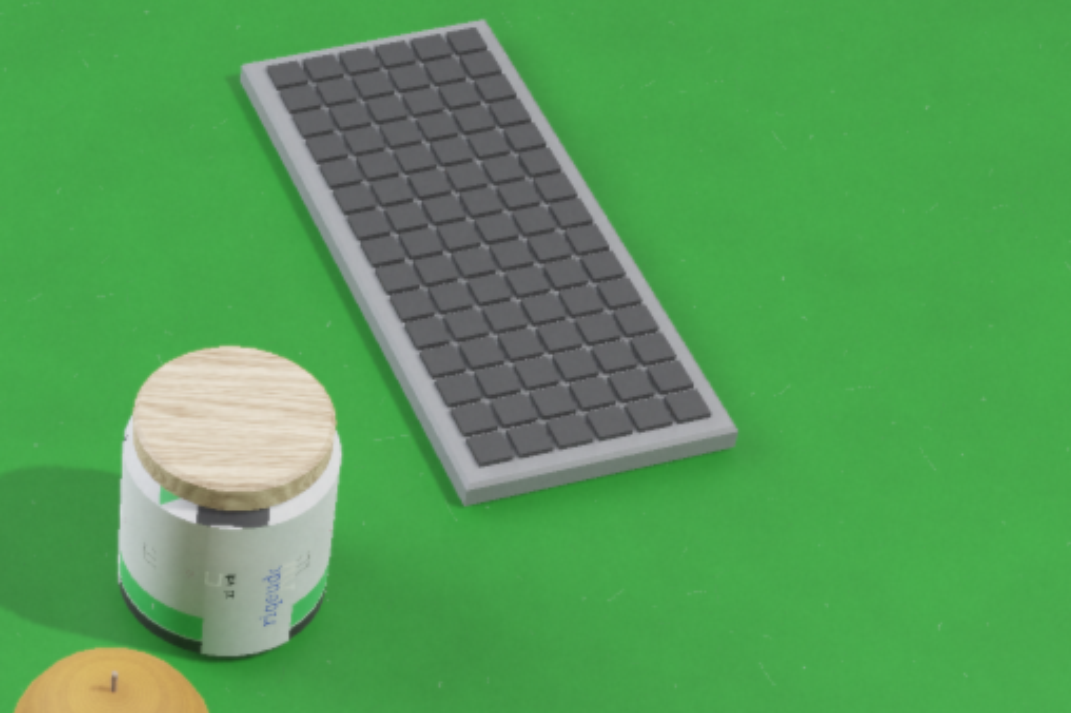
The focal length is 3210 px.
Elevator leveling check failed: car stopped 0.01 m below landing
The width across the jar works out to 0.09 m.
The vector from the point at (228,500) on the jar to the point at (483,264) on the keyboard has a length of 0.27 m.
